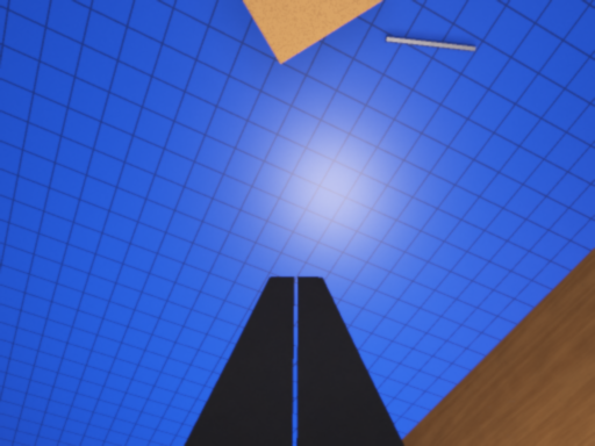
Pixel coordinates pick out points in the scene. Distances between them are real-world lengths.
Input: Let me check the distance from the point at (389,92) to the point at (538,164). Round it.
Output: roughly 14 centimetres
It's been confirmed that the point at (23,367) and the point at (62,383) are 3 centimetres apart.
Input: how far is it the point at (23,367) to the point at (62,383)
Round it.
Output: Straight line: 3 centimetres.
